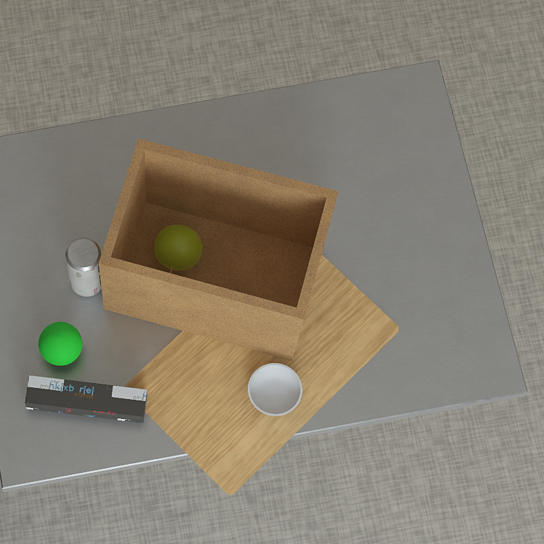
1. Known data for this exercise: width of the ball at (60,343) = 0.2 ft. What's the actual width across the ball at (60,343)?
0.2 ft
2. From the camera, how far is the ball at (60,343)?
About 7.4 ft
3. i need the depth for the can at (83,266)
About 7.3 ft
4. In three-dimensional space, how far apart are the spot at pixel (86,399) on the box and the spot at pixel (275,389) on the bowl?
About 0.9 ft
